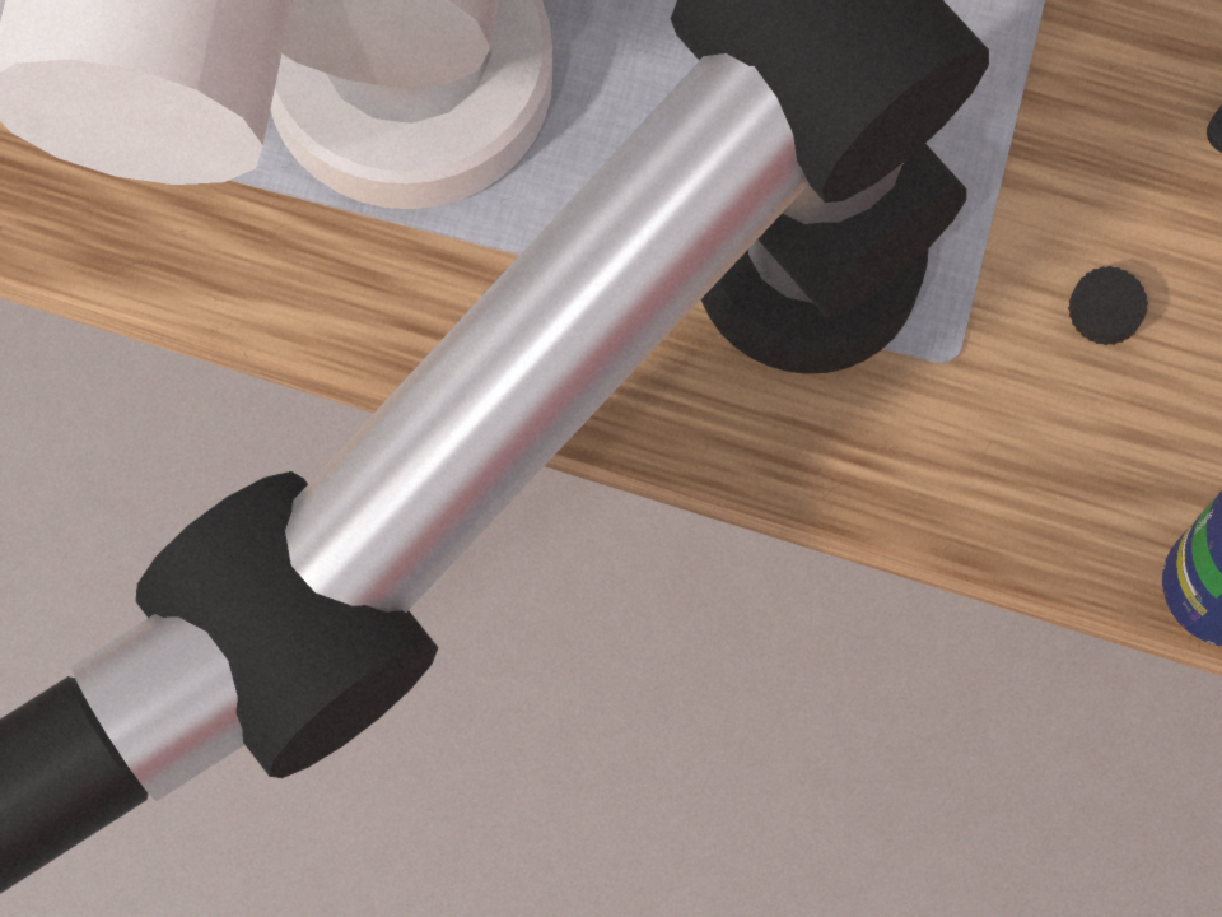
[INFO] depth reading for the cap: 1061 mm
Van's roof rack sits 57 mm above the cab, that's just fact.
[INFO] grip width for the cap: 32 mm
